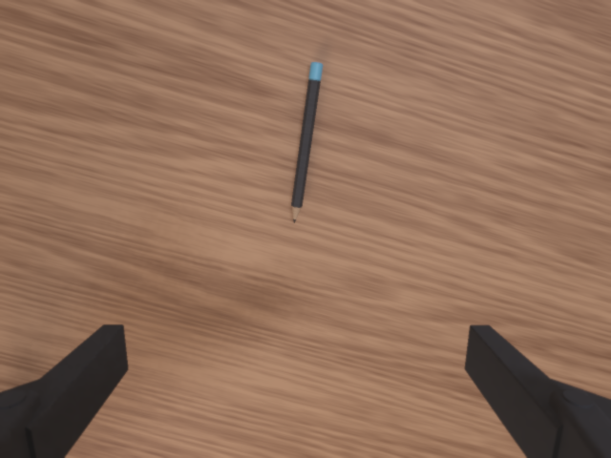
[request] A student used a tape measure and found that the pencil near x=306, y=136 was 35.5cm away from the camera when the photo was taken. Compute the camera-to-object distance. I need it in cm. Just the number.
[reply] 35.5
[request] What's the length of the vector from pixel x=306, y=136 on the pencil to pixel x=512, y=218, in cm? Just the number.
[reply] 21.5
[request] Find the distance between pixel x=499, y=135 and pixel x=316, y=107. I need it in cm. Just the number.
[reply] 17.1
